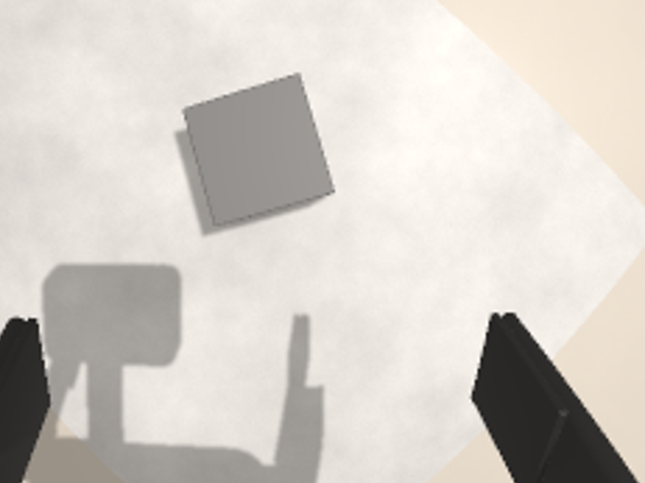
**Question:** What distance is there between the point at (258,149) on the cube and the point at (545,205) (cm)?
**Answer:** 17.7

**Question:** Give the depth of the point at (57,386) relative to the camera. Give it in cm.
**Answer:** 36.1

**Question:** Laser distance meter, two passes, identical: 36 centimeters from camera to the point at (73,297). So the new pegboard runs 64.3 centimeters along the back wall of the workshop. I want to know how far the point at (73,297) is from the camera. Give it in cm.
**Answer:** 36

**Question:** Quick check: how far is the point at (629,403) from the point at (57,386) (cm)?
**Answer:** 36.8

